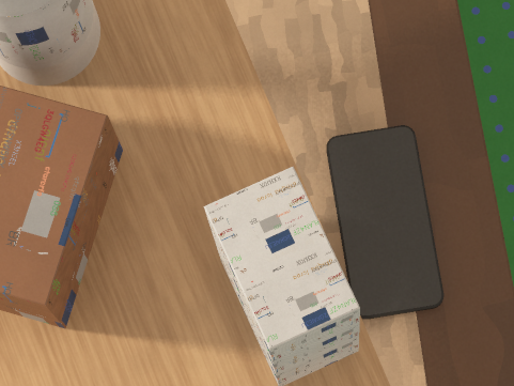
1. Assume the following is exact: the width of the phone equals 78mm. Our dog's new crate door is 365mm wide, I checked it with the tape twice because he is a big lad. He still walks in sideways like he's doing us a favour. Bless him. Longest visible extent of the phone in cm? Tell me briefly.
16.4cm.
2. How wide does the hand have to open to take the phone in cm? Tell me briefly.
7.8cm wide.
